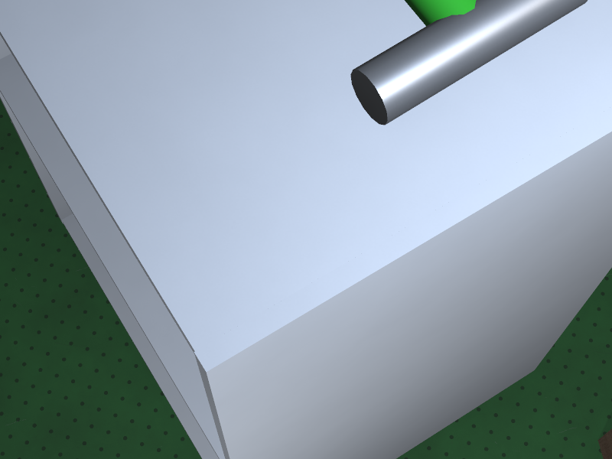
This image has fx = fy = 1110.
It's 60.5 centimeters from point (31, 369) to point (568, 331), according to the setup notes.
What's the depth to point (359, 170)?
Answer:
That's 55.8 centimeters.
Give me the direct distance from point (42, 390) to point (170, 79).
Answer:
Straight line: 73.1 centimeters.
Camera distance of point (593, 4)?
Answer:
That's 59.8 centimeters.
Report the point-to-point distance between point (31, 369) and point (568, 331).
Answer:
60.5 centimeters, as you mentioned.
